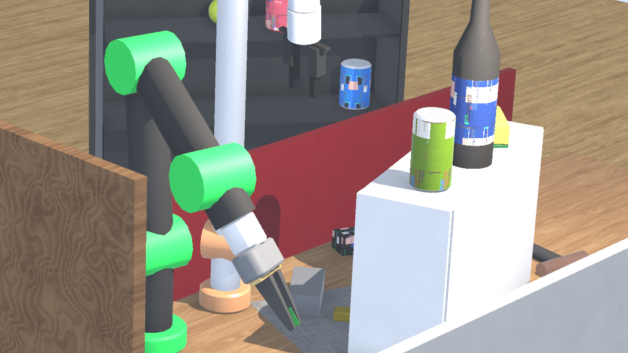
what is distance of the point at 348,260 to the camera 3.38 metres
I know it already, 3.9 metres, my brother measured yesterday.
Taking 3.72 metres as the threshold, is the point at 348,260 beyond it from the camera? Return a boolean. true
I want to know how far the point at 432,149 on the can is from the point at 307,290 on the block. 0.46 metres
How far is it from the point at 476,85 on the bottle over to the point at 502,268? 0.41 metres
